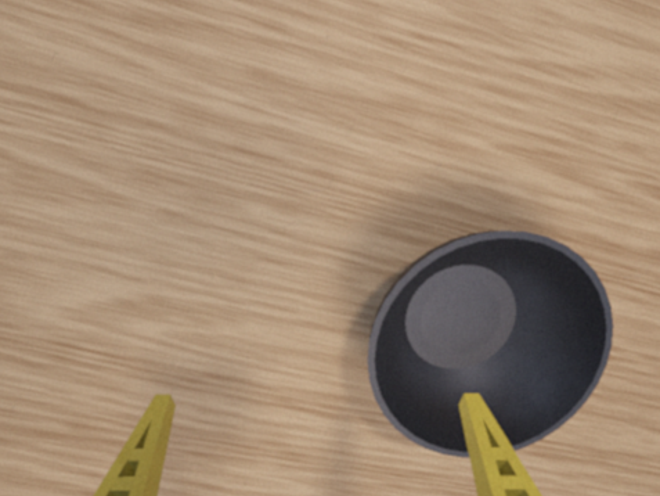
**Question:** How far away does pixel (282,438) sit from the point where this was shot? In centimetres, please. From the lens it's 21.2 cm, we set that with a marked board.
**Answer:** It's 21.2 cm away.

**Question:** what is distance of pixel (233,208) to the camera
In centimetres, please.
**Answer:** 18.1 cm.

